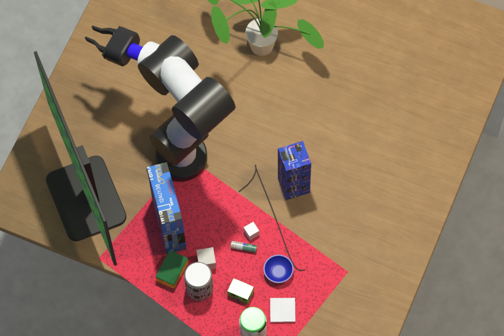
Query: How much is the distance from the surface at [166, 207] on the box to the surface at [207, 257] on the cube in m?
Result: 0.22 m
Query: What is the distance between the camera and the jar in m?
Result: 4.52 m
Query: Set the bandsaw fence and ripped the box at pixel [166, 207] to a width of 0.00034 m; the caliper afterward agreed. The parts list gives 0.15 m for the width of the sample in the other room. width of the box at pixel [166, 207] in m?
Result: Roughly 0.06 m. The 0.00034 m figure must have the wrong number or unit.
